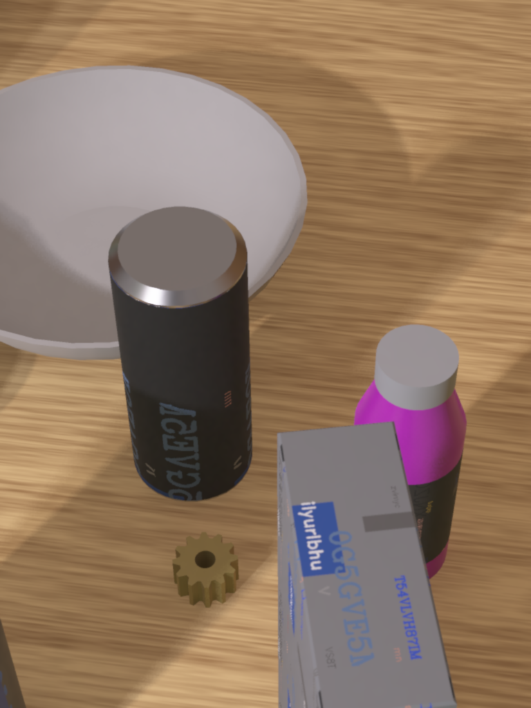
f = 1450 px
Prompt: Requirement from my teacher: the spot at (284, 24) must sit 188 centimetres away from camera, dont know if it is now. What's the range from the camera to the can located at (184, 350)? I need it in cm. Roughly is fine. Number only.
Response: 55

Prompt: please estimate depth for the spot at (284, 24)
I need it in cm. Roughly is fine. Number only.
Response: 86

